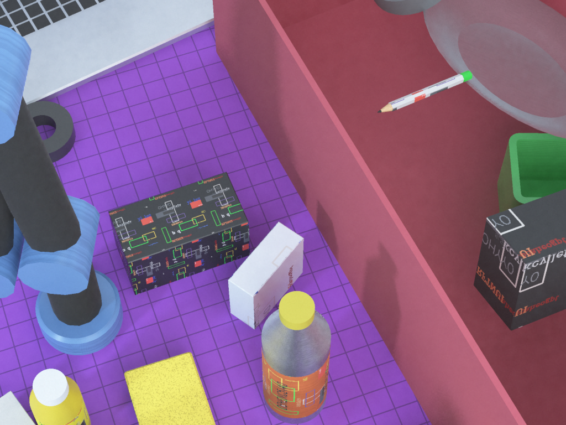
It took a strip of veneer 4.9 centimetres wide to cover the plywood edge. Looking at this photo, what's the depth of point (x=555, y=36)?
142.9 centimetres
